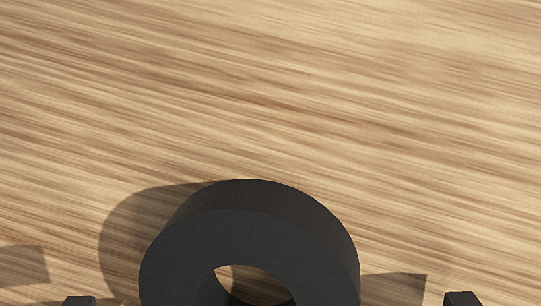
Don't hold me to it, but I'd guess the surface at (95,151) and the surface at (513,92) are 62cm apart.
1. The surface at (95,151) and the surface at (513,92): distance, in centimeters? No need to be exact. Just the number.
12
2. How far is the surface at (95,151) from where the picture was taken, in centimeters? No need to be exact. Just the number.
14
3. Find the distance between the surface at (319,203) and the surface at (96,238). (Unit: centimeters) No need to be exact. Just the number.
8
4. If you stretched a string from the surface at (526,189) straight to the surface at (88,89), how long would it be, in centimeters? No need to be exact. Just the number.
13
